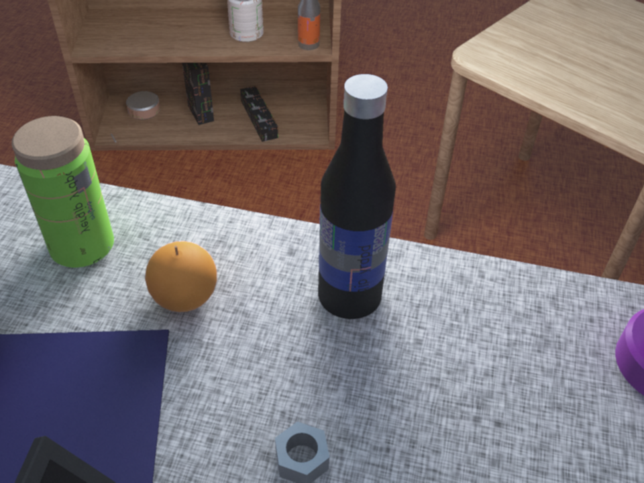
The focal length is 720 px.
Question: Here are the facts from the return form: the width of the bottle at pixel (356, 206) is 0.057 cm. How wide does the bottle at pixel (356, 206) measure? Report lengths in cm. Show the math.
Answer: 0.057 cm can't be right, so I'll go by the picture.
Distance from the camera ~ 56.2 cm
Edge pixels: (321, 195), (394, 198)
Size in the image = sqrt((394 - 321)**2 + (198 - 195)**2) = 73 px
True size = distance from the camera * size in the image / focal length = 56.2 * 73 / 720 = 5.7 cm
